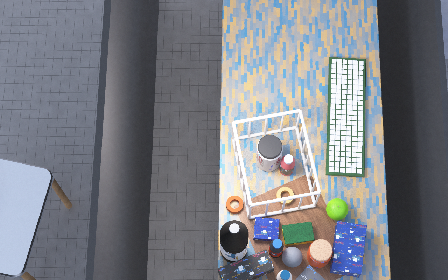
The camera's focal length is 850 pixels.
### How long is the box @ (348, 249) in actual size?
0.6 ft

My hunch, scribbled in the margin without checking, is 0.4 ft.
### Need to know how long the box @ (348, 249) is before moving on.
0.6 ft

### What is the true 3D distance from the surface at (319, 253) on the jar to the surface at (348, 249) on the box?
0.4 ft

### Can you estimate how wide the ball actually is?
0.2 ft

